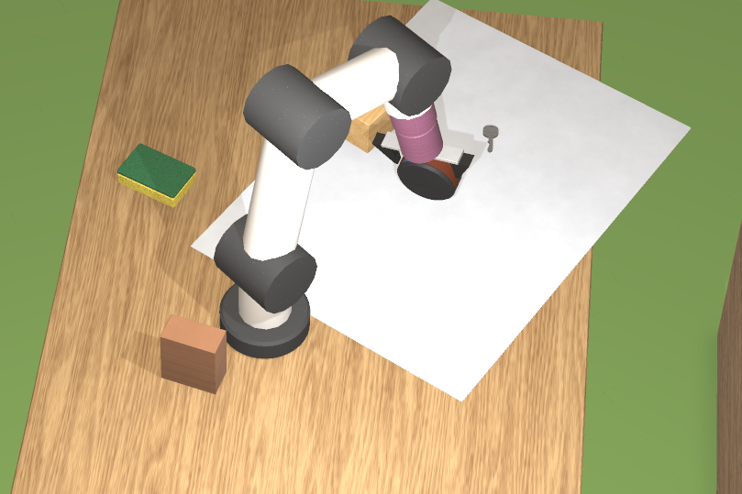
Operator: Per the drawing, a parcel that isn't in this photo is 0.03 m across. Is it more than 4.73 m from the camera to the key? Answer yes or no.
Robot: No
